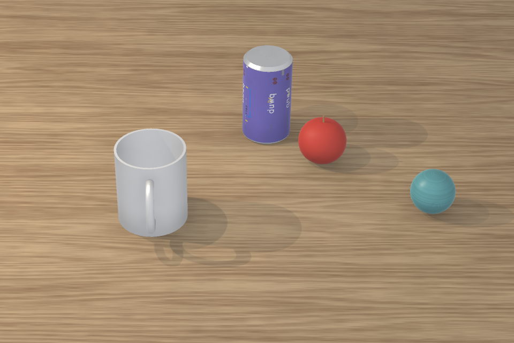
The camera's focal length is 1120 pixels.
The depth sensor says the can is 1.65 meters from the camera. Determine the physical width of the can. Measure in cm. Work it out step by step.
Distance from the camera = 165.0 cm (given)
Opposite edges: (242, 94), (290, 95)
Size in the image = √((290 − 242)² + (95 − 94)²) = 48 px
Physical size = distance from the camera × size in the image / focal length = 165.0 × 48 / 1120 = 7.1 cm
